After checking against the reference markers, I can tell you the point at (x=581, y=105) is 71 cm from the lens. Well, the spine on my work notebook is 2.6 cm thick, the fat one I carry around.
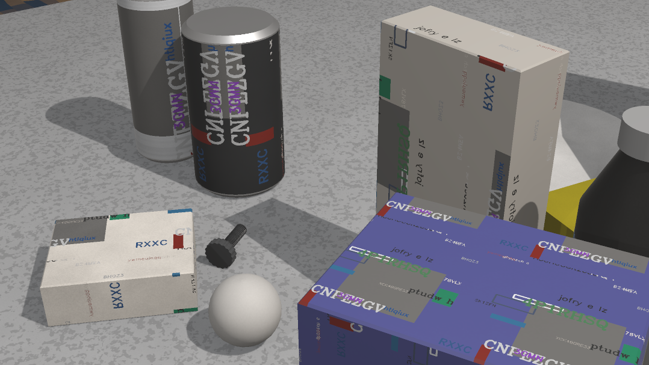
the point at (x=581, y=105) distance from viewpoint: 71 cm
